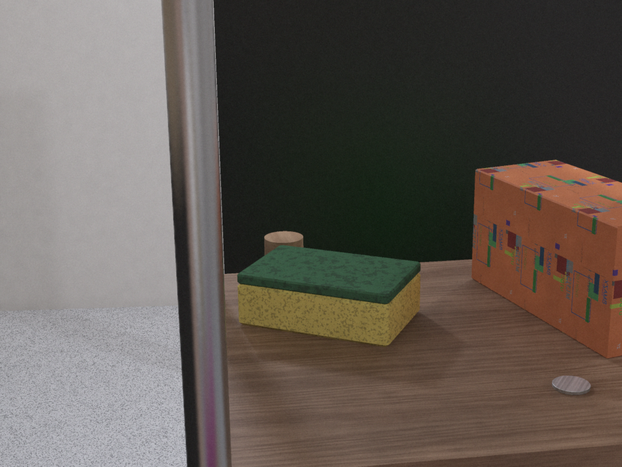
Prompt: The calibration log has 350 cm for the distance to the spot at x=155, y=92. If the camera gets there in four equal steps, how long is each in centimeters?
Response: That would be 87.5 cm.

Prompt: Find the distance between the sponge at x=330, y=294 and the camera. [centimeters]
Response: That's 56.3 cm.

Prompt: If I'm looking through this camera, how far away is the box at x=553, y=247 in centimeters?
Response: 57.4 cm.

